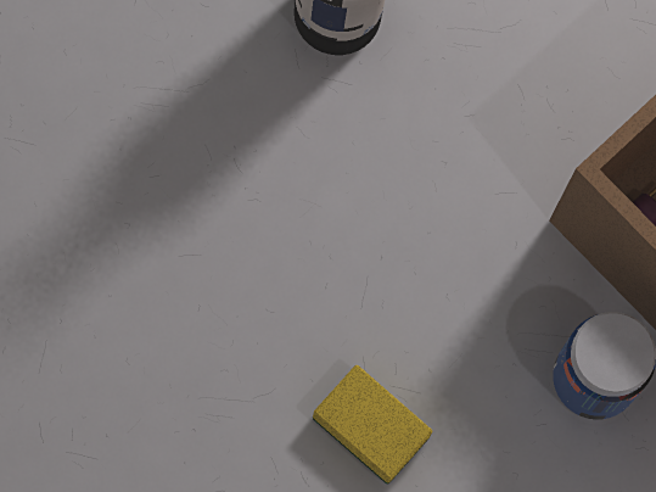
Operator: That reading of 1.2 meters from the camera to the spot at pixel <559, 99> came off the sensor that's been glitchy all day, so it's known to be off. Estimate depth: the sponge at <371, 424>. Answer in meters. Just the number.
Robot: 2.19
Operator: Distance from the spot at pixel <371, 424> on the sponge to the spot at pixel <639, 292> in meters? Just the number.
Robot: 0.25
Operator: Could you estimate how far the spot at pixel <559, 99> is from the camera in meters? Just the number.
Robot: 2.29
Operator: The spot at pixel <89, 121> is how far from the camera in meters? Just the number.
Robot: 2.27
